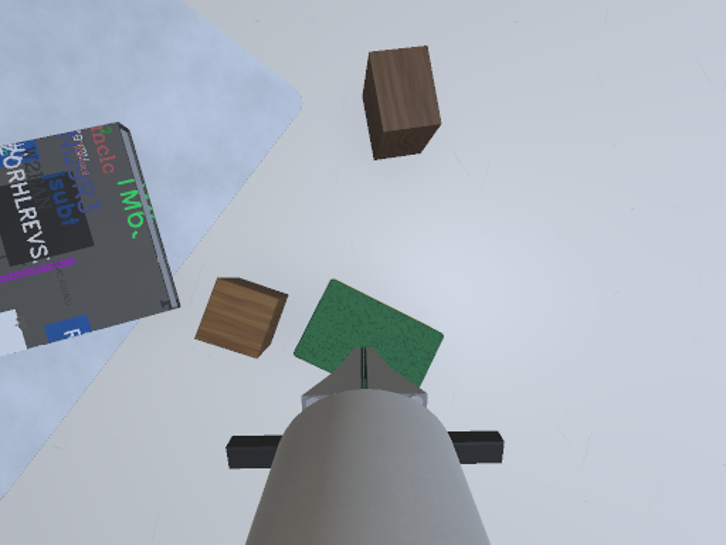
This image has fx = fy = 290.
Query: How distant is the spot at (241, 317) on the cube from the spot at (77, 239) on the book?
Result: 13.6 cm.
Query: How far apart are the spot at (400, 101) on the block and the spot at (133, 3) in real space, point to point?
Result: 22.4 cm.
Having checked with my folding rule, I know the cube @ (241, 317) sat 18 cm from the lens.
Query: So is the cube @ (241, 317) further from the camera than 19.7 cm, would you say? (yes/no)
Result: No.
